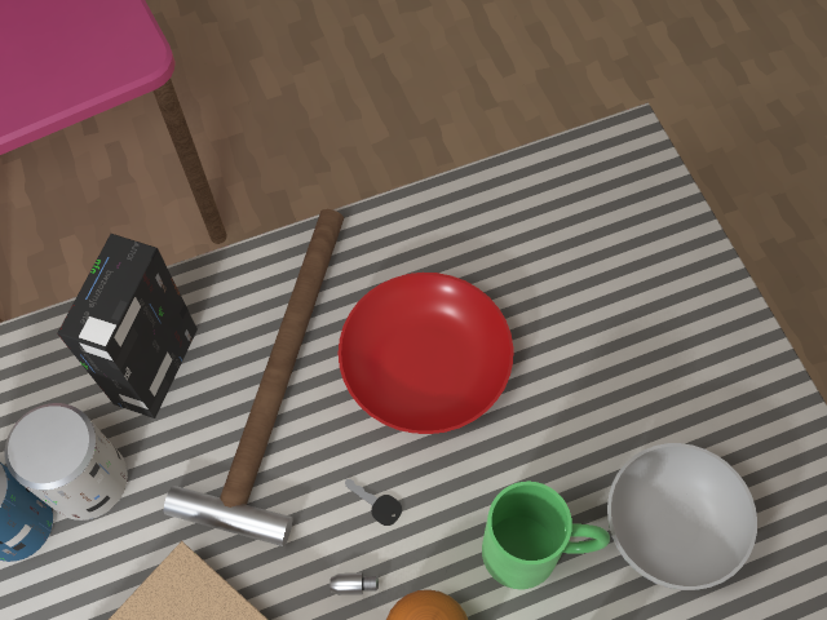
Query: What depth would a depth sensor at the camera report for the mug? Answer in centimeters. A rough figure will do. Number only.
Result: 93
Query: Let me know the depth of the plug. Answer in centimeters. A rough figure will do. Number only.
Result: 90
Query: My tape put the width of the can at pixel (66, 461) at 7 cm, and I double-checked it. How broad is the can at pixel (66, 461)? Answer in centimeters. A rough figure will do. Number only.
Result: 7
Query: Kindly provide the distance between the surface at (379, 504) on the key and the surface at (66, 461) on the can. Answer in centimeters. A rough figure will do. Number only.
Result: 27
